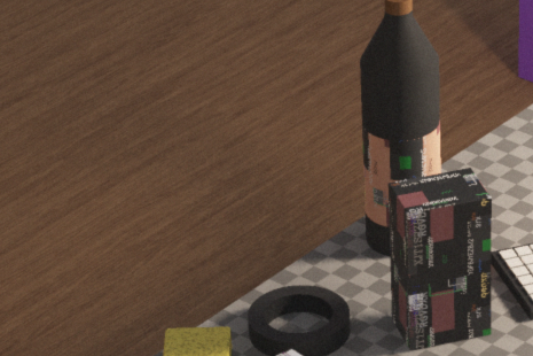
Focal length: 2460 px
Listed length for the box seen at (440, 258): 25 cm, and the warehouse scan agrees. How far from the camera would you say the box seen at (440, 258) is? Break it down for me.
Physical size = 25.0 cm (your figure)
Edge pixels: (439, 173), (443, 343)
Size in the image = √((443 - 439)² + (343 - 173)²) = 170 px
Distance = focal length × physical size / size in the image = 2460 × 25.0 / 170 = 361.8 cm
